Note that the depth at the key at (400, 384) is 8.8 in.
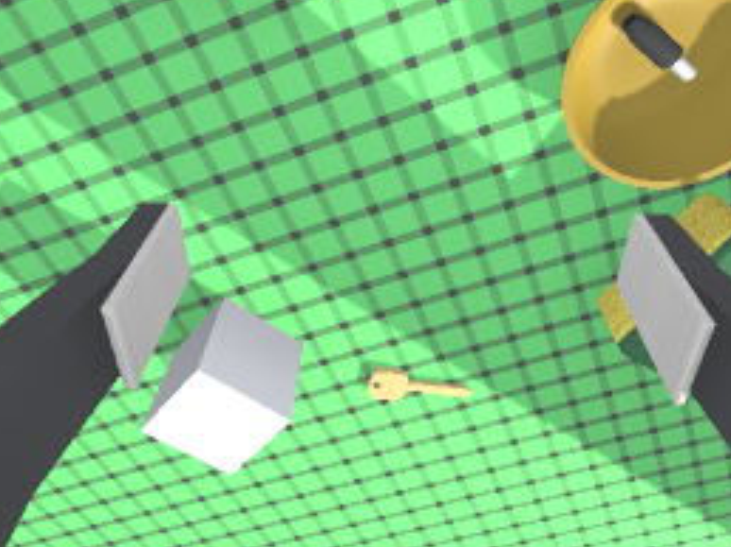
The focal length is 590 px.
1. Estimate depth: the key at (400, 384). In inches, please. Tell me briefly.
8.8 in from the camera.
